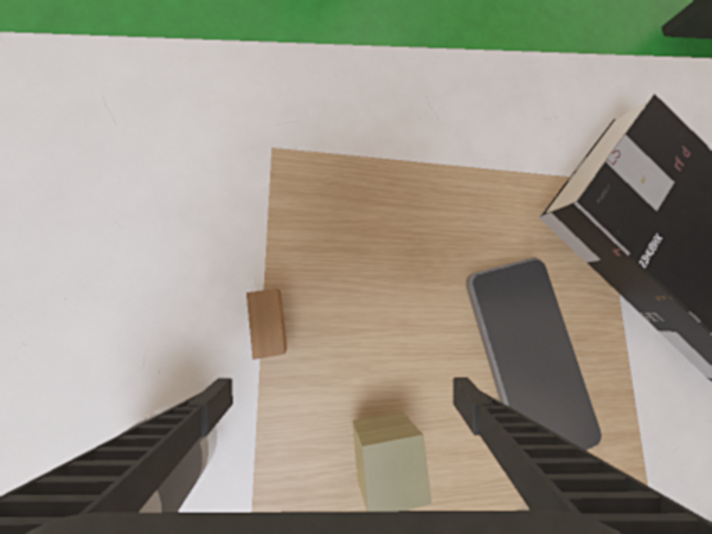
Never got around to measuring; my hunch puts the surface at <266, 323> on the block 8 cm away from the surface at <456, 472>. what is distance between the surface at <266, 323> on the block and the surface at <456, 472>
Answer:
16.7 cm
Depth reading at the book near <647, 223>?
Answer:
21 cm
